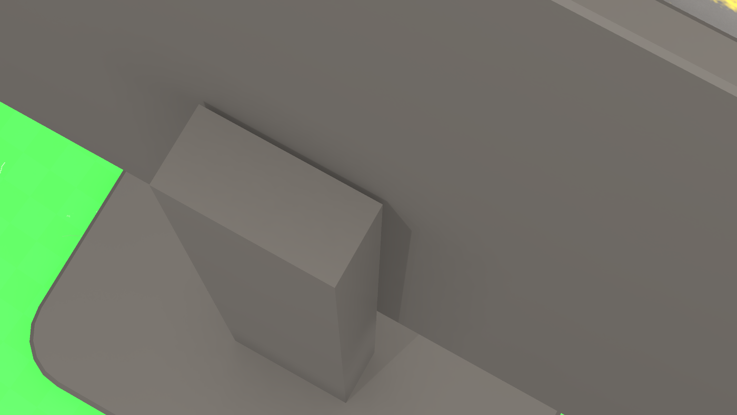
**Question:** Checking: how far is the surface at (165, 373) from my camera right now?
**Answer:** About 25.5 inches.

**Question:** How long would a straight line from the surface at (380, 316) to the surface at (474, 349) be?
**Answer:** About 5.4 inches.

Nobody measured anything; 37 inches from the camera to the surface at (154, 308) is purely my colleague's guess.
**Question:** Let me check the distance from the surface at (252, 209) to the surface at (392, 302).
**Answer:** About 5.7 inches.

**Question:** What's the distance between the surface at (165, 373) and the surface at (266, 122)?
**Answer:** About 11.4 inches.

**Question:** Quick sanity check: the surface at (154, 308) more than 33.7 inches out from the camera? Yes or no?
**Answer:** No.

